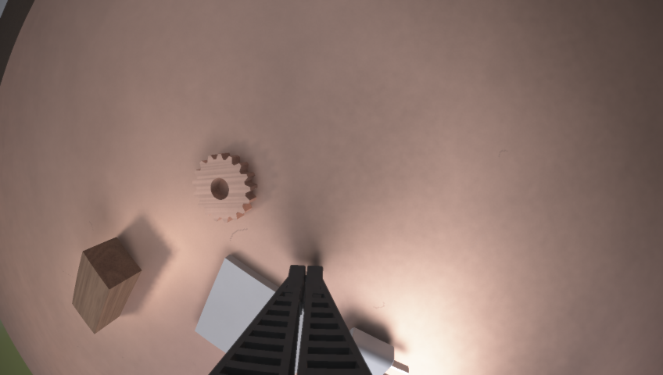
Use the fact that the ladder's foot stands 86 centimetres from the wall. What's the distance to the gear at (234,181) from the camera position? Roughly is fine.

The z-distance from the camera to the gear at (234,181) is 14 centimetres.

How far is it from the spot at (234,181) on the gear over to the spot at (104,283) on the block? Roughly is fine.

In the real scene, the spot at (234,181) on the gear and the spot at (104,283) on the block are separated by 12 centimetres, point to point.

